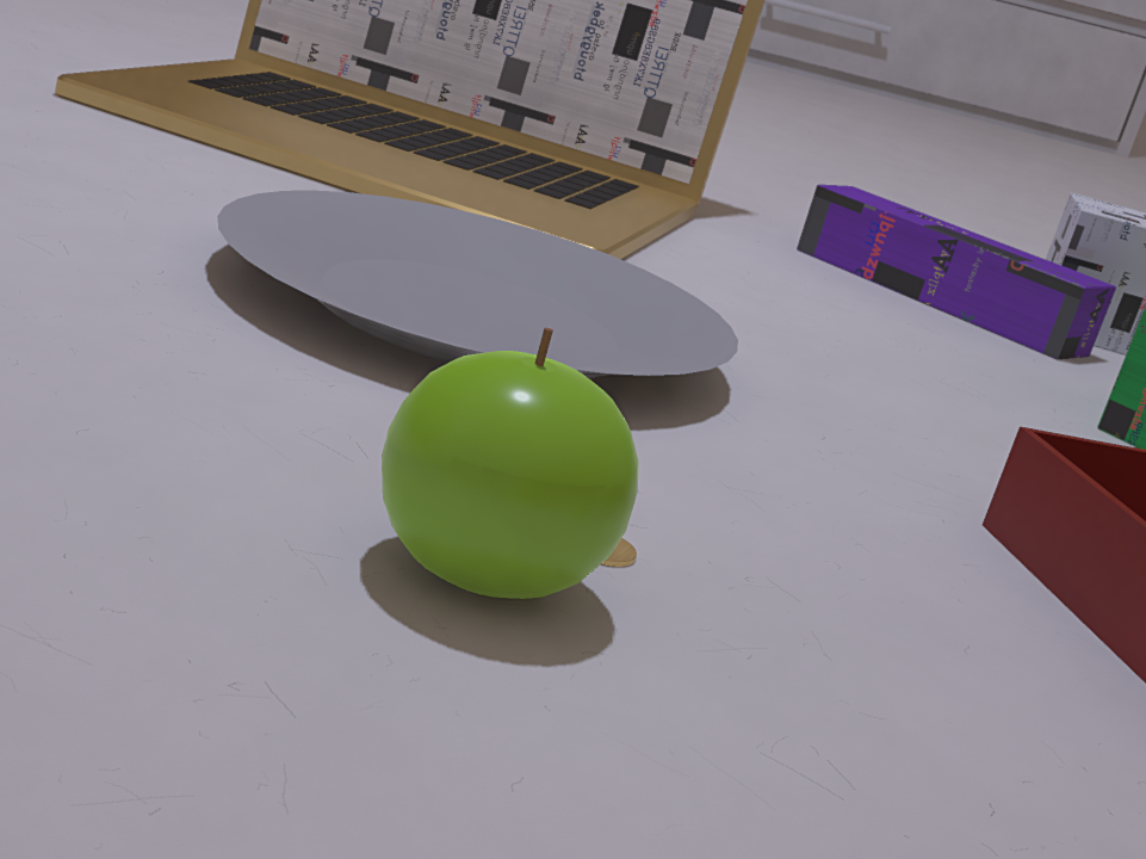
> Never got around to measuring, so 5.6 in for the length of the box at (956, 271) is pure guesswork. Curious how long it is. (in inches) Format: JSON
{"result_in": 7.3}
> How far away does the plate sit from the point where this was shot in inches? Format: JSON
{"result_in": 29.7}
